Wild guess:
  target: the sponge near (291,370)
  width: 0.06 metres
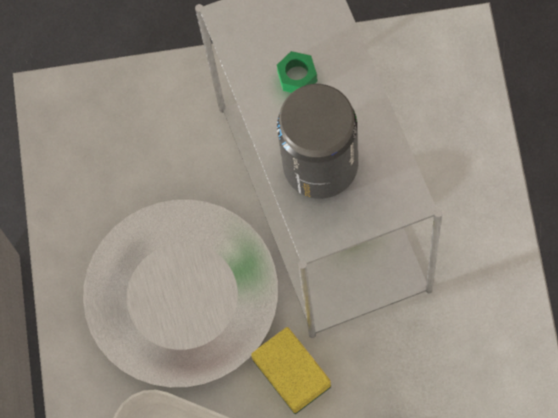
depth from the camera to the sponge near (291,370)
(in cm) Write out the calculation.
True size: about 5.7 cm
Opposite edges: (271, 385), (310, 355)
Size in pixels = sqrt((310 - 271)^2 + (385 - 355)^2) = 49 px
Focal length: about 1600 px
Distance from the camera = focal length * true size / size in pixels = 1600 * 5.7 / 49 = 186.1 cm
